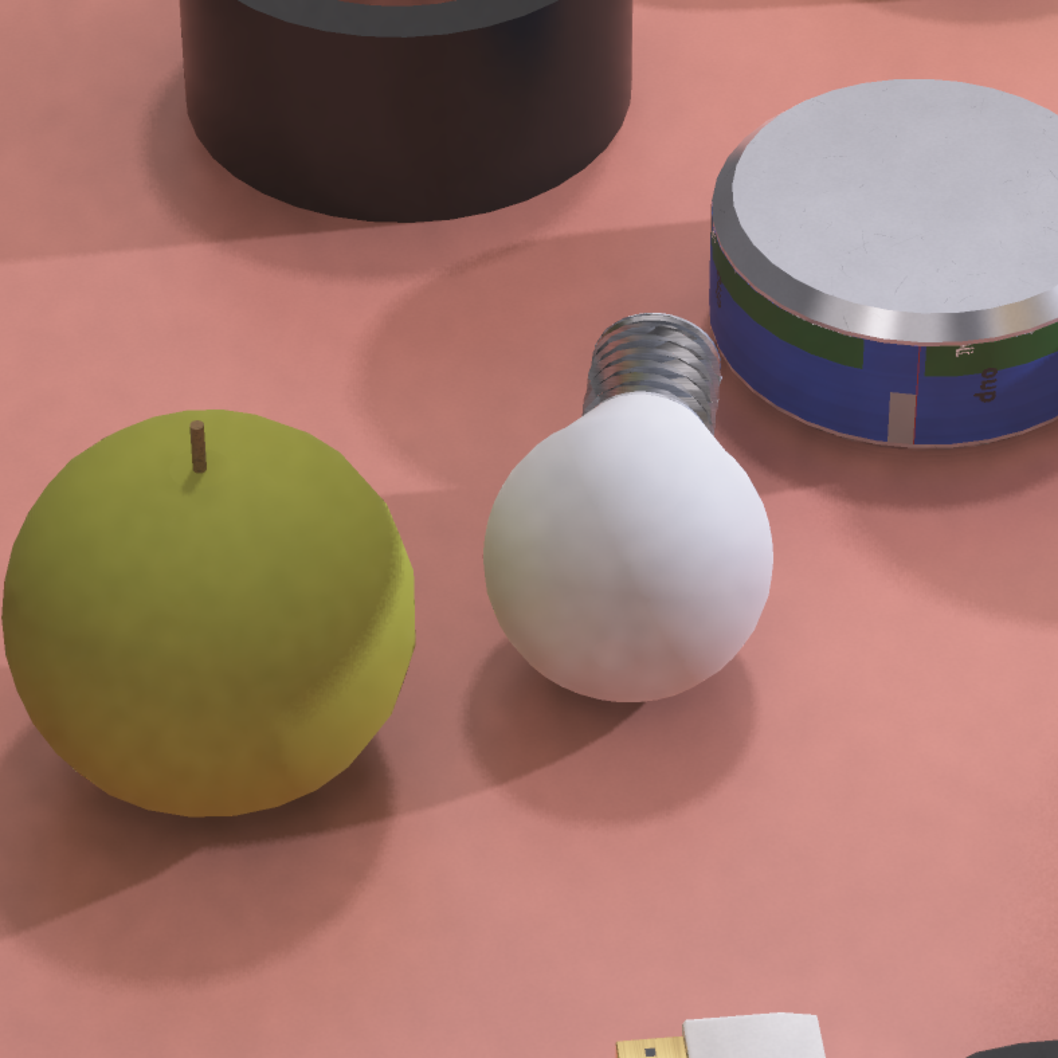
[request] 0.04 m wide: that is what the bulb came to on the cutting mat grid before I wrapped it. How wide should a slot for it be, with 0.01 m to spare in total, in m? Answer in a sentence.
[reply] That would be 0.05 m.
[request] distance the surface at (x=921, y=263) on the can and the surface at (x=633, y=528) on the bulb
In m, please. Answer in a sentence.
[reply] The segment joining the surface at (x=921, y=263) on the can and the surface at (x=633, y=528) on the bulb has a length of 0.09 m.
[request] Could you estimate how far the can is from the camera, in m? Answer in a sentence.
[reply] The z-distance from the camera to the can is 0.74 m.
